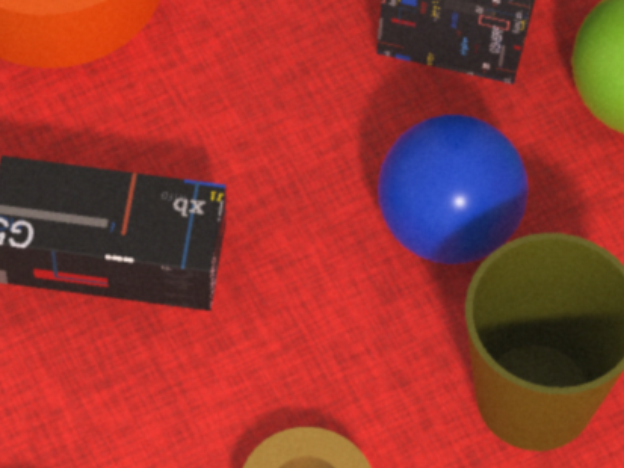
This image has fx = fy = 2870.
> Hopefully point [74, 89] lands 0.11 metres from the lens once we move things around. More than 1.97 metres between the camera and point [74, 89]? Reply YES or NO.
NO
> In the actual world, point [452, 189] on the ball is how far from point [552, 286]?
roughly 0.06 metres
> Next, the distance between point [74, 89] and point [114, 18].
roughly 0.04 metres
